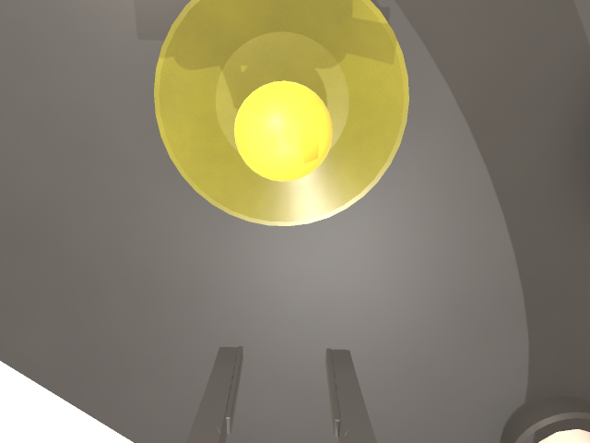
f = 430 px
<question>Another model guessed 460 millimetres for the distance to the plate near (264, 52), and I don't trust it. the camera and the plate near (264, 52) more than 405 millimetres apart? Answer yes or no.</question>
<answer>no</answer>
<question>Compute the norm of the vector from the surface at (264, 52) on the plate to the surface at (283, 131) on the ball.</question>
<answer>70 millimetres</answer>
